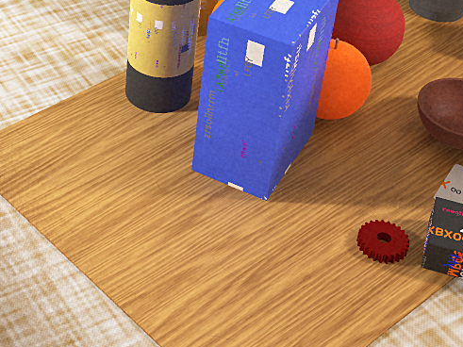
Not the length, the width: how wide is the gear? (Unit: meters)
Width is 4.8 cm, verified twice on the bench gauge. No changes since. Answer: Using the given value, 0.048 meters.
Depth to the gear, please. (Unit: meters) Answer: The depth is 1.024 meters.
